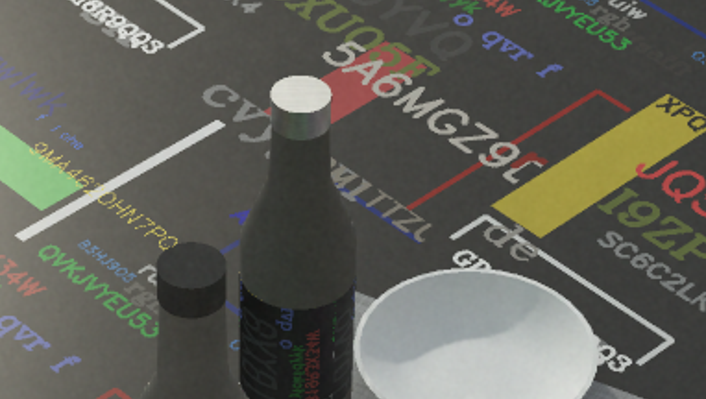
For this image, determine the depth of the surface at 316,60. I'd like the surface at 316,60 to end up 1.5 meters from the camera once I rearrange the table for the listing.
1.9 meters

